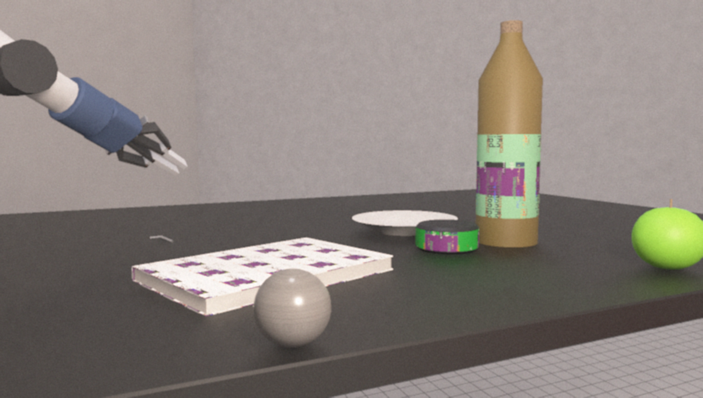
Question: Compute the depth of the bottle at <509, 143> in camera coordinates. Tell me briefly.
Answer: 73.1cm, roughly.

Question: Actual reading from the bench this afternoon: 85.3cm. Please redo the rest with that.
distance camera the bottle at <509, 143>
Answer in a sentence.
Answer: The depth is 85.3cm.

